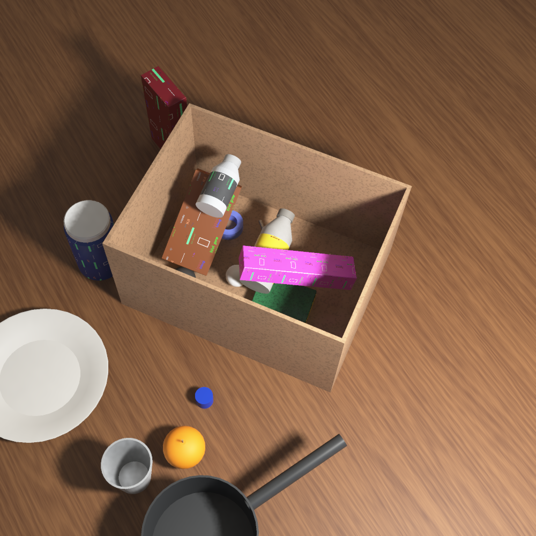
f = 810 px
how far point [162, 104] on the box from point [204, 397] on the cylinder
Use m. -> Roughly 0.52 m.
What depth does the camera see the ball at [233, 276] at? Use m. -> Roughly 1.42 m.
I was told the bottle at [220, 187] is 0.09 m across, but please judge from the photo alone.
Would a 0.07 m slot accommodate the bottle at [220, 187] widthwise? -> Yep.
